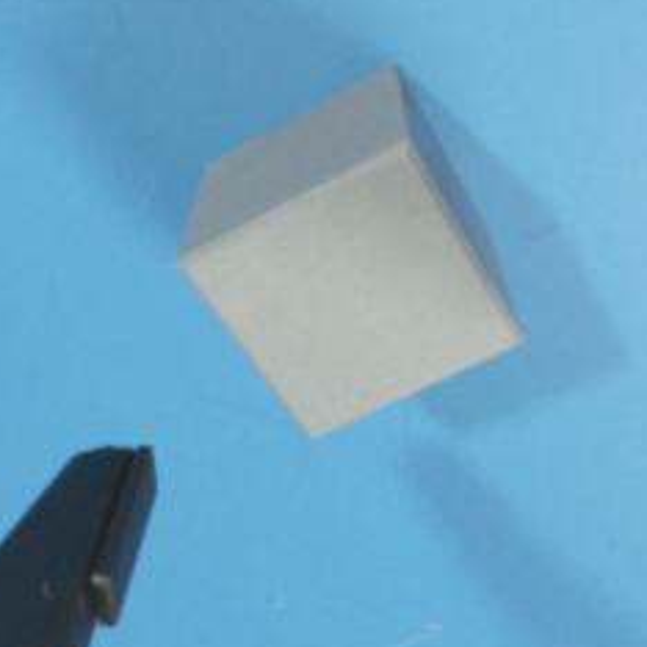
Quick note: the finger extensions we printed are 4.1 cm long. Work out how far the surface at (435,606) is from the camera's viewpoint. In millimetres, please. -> 188
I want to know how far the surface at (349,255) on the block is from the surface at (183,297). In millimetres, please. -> 49
